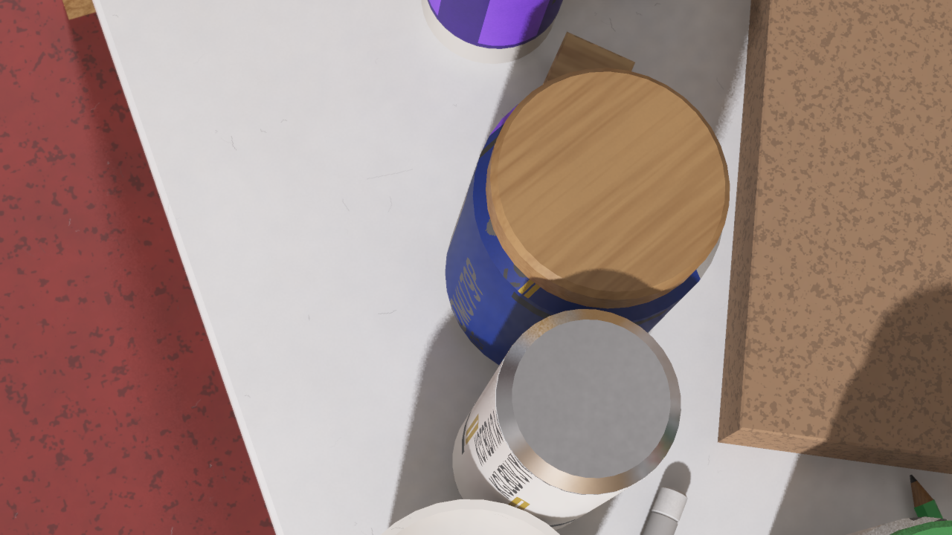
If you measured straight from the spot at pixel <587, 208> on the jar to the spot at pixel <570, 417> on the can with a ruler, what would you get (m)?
About 0.068 metres, straight-line.

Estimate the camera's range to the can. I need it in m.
Roughly 0.439 metres.

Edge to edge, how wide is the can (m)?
About 0.051 metres across.

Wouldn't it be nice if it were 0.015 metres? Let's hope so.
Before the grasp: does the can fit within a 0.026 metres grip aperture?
Nope.

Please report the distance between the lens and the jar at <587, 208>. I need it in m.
Estimated at 0.471 metres.

